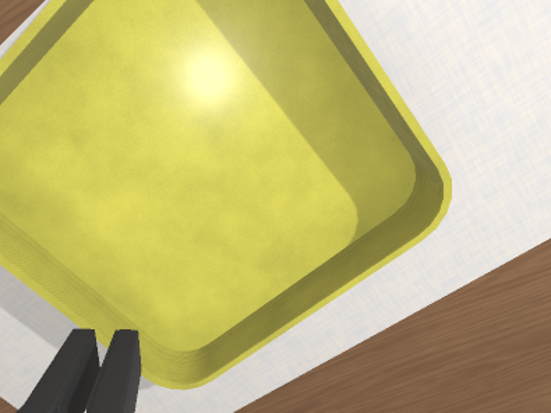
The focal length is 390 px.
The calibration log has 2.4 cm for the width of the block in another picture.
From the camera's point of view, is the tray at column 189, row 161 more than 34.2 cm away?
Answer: Nope
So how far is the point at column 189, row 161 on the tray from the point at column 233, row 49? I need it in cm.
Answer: 6.4
